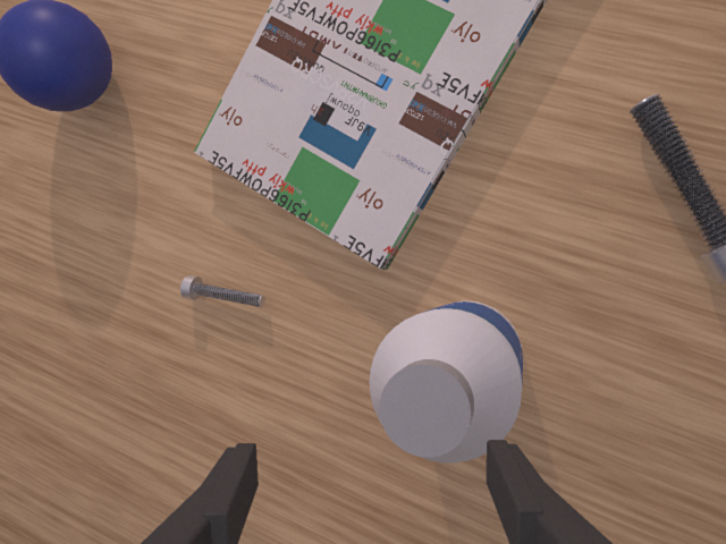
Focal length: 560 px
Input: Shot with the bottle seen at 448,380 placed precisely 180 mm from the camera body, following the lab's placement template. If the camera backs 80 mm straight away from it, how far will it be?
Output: That would be 260 mm.
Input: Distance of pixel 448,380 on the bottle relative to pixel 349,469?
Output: Straight line: 179 mm.
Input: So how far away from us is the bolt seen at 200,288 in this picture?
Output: That's 351 mm.
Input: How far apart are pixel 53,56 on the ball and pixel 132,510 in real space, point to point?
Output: Straight line: 292 mm.
